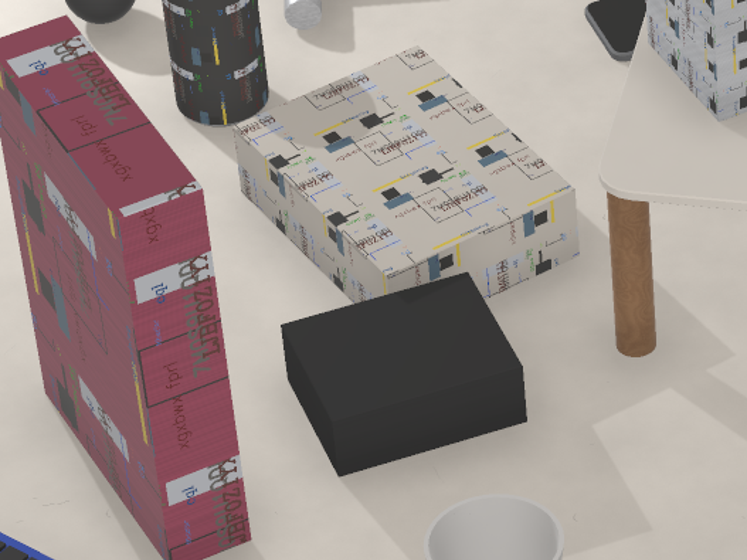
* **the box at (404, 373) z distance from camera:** 3.04 m
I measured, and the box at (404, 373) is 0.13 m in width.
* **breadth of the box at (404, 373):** 0.13 m
